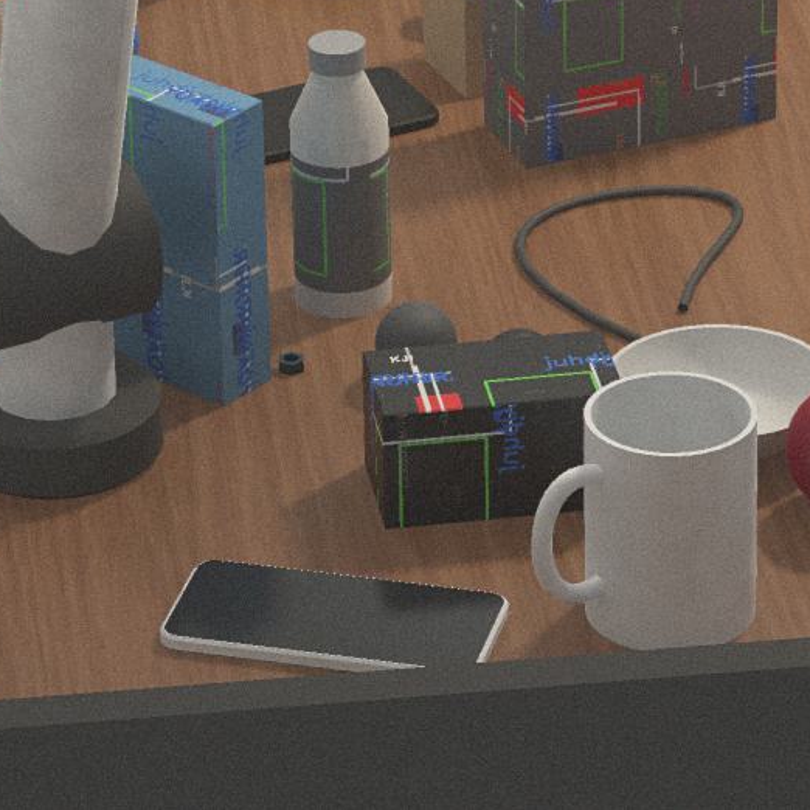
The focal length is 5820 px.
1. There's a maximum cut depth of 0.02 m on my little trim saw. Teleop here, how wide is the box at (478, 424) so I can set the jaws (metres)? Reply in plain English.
The span of the box at (478, 424) from edge to edge is 0.11 m.
